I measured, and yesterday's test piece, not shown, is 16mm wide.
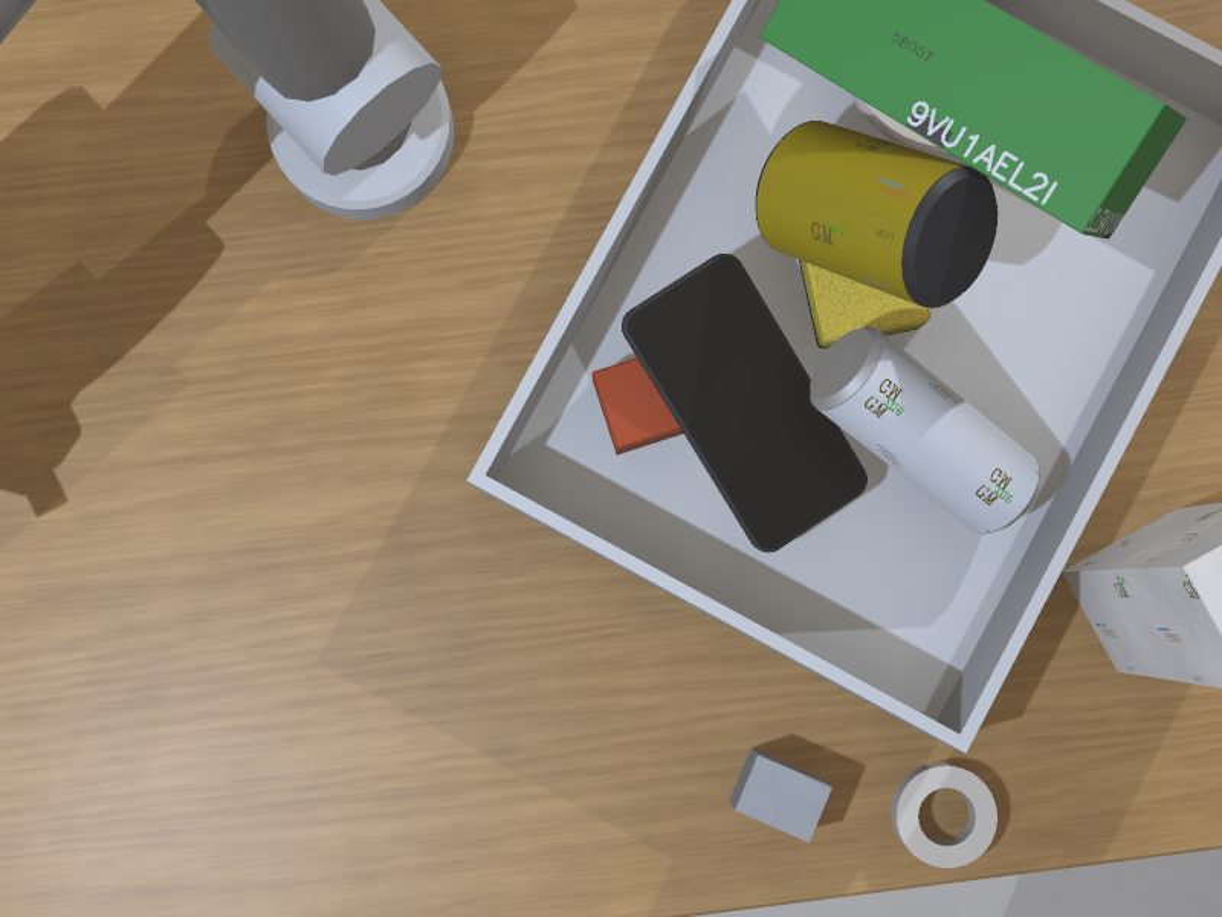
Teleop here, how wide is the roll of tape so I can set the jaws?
59mm.

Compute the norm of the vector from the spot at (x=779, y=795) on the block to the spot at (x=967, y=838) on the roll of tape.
113mm.

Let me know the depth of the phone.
955mm.

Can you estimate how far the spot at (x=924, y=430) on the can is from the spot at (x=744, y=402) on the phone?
100mm.

